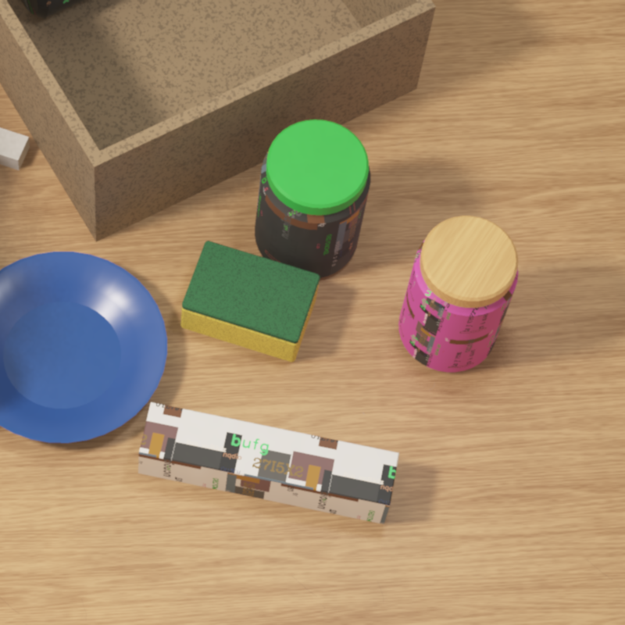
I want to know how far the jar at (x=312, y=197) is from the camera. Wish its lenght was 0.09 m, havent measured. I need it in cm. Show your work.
True size ≈ 11.9 cm
Edges: (296, 267), (327, 121)
Size in the image = sqrt((327 - 296)^2 + (267 - 121)^2) = 149 px
Focal length ≈ 2100 px
Depth = focal length * true size / size in the image = 2100 * 11.9 / 149 = 167.7 cm
